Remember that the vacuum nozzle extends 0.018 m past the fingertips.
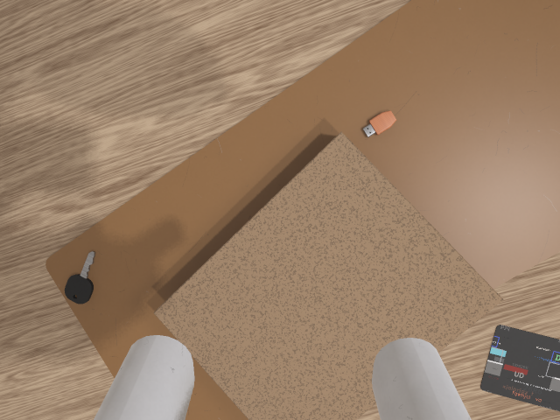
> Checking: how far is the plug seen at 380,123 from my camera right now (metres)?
Roughly 0.311 m from the viewpoint.
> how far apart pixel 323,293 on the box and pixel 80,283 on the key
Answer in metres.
approx 0.216 m
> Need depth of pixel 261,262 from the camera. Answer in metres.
Roughly 0.303 m from the viewpoint.
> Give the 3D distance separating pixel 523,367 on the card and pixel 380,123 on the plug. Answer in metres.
Approximately 0.217 m.
